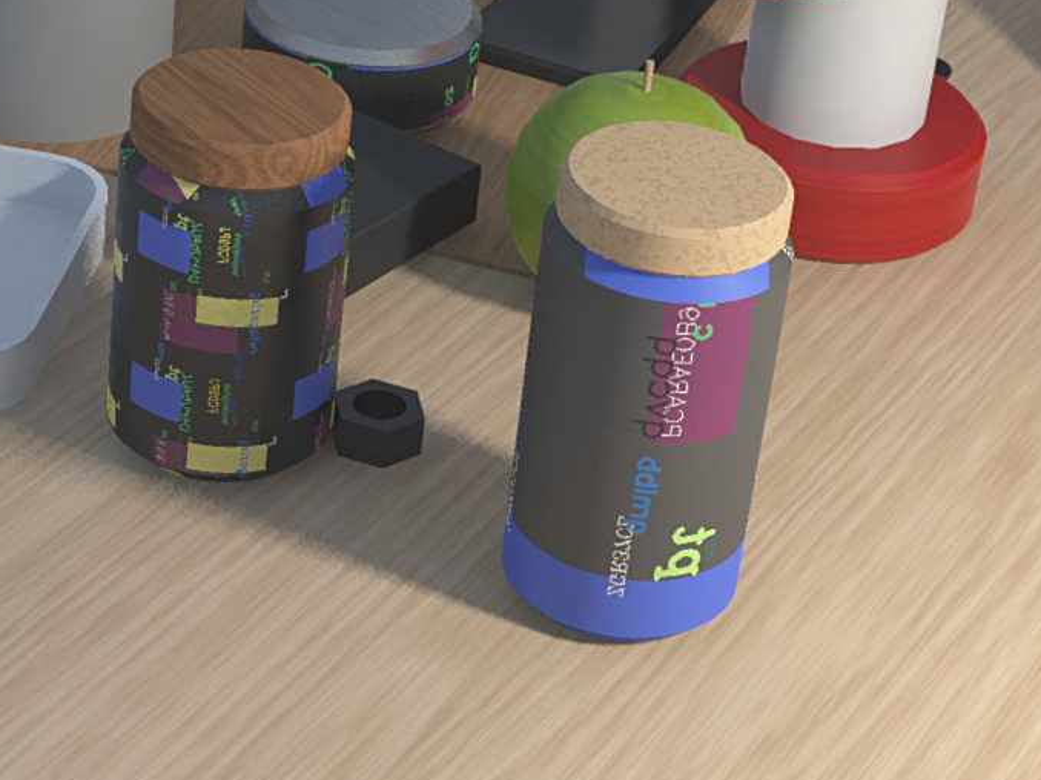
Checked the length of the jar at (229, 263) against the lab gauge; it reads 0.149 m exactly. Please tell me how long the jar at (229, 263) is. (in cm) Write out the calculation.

Physical size = 14.9 cm (as stated)
No estimate is needed, so the answer is 14.9 cm.
